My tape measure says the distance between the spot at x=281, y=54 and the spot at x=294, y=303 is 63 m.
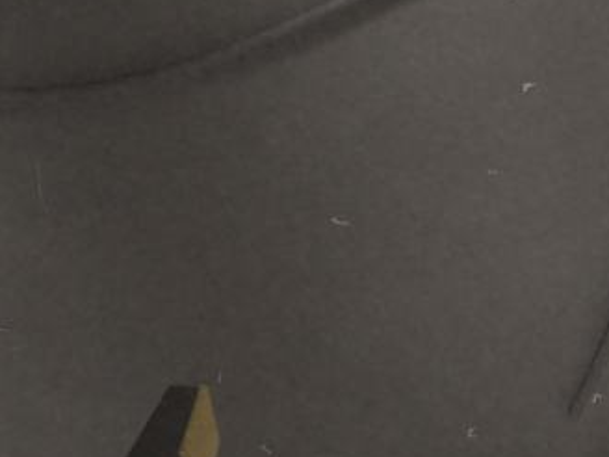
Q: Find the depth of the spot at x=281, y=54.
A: About 136 millimeters.
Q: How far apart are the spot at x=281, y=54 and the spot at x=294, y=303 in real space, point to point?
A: I think there's been a mix-up: it looks like 63 millimeters, not 63 m.
